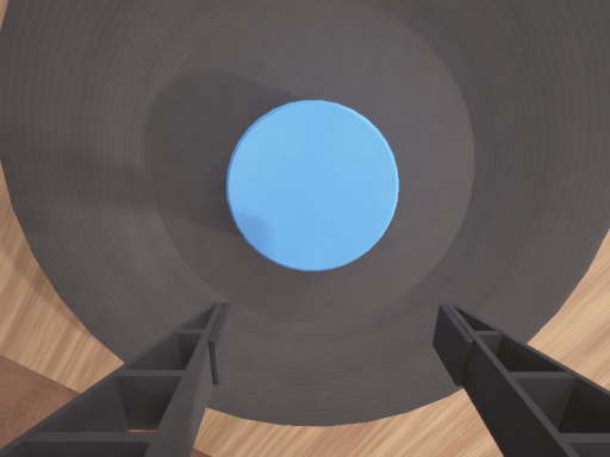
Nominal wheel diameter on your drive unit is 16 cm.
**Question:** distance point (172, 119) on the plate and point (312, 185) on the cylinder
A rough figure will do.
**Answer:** About 7 cm.

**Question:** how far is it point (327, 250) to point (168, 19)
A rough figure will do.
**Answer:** About 10 cm.

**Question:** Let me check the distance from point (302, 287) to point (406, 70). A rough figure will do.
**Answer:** About 10 cm.

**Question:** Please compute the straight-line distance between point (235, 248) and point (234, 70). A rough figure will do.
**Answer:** About 7 cm.

